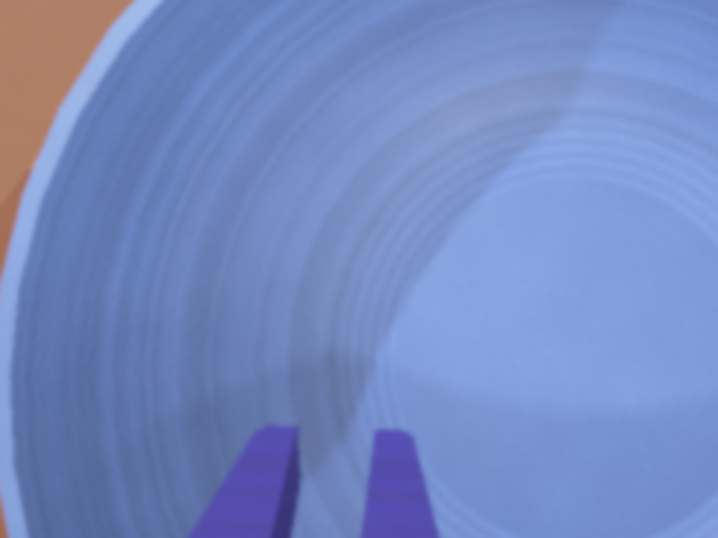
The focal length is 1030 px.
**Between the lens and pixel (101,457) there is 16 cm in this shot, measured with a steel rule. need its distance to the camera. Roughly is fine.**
16 cm

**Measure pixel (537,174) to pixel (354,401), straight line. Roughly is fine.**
5 cm

